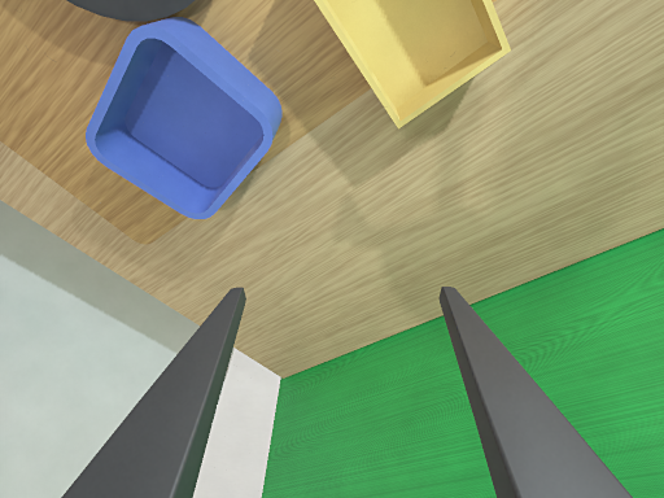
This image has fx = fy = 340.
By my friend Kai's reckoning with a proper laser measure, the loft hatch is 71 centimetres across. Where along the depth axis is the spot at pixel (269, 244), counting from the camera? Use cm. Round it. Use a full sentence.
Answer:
The camera depth at the spot at pixel (269, 244) is 38 centimetres.
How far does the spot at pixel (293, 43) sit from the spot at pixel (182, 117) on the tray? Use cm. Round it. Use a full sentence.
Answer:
The distance from the spot at pixel (182, 117) on the tray to the spot at pixel (293, 43) is 11 centimetres.
